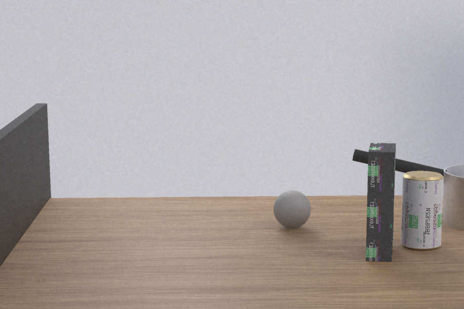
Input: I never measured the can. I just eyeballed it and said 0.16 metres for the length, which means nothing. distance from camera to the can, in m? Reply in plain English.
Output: It's about 1.68 metres away.
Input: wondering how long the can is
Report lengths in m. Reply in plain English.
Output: Roughly 0.13 metres.
